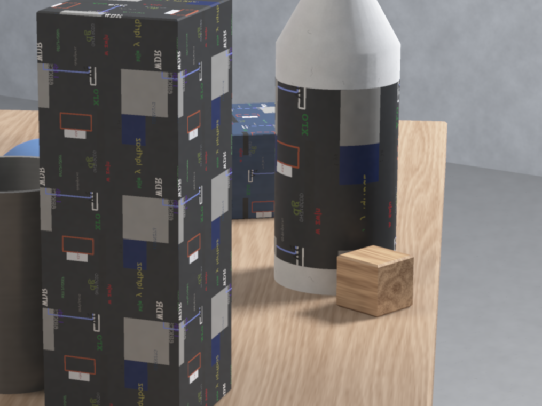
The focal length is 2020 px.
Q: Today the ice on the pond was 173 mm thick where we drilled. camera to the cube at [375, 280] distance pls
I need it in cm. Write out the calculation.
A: True size: about 4.2 cm
Edge pixels: (336, 280), (412, 282)
Size in the image = sqrt((412 - 336)^2 + (282 - 280)^2) = 76 px
Depth = focal length * true size / size in the image = 2020 * 4.2 / 76 = 111.6 cm
